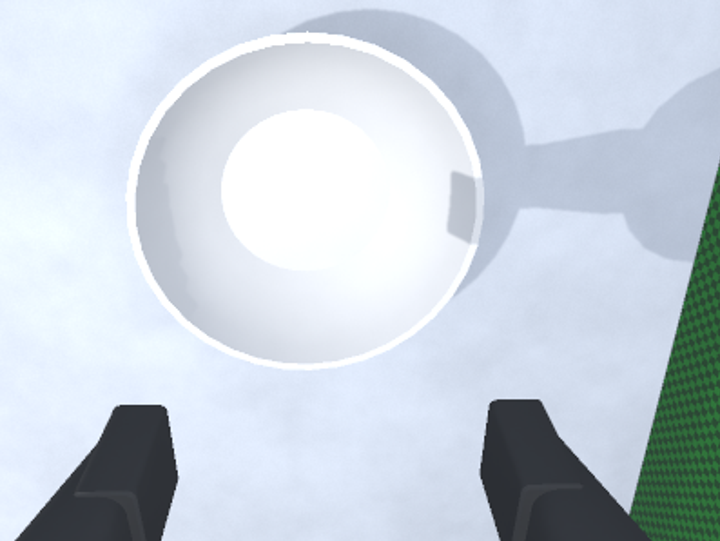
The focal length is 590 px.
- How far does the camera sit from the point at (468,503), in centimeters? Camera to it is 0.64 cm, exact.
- It looks closer to 33.9 cm, so I'd double-check that 0.64 cm.
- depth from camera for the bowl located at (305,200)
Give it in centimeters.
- 24.5 cm.
